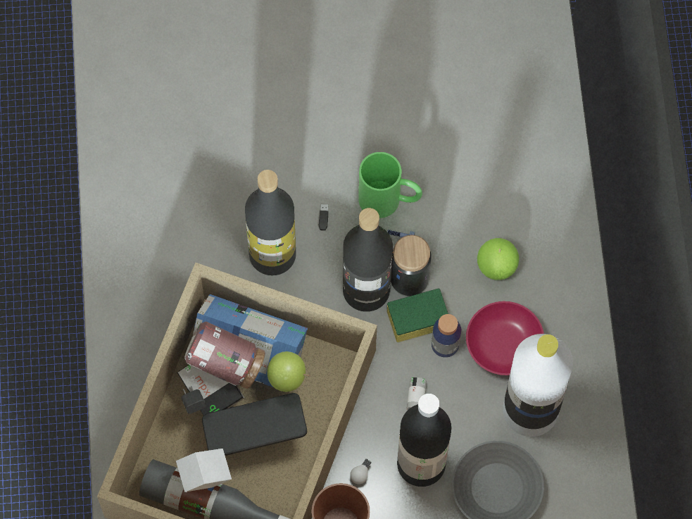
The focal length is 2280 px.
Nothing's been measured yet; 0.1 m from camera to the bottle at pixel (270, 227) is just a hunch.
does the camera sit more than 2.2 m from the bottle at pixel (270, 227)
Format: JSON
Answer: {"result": true}
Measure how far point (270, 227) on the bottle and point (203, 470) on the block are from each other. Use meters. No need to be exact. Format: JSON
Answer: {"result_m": 0.4}
